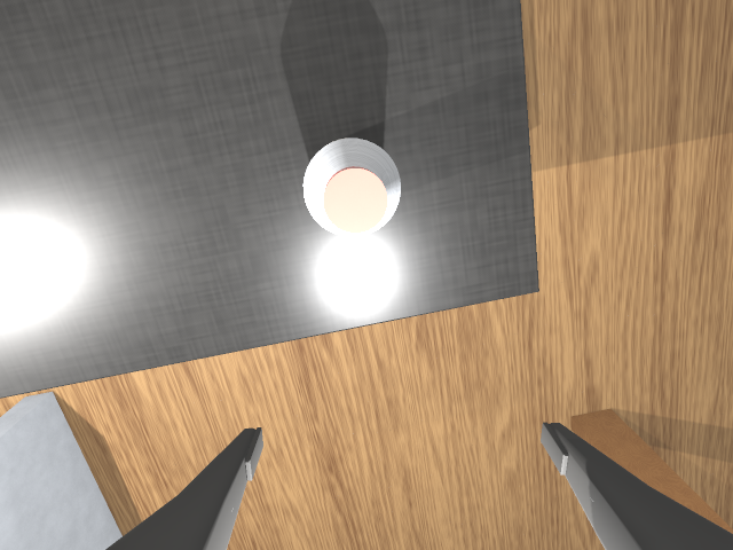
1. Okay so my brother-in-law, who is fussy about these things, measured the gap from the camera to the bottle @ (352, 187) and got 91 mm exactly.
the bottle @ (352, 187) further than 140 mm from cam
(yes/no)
No.
